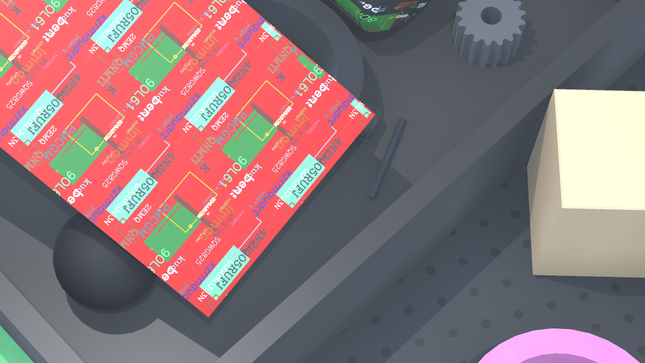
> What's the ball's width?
about 48 mm
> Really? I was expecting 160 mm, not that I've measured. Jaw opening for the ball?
about 48 mm
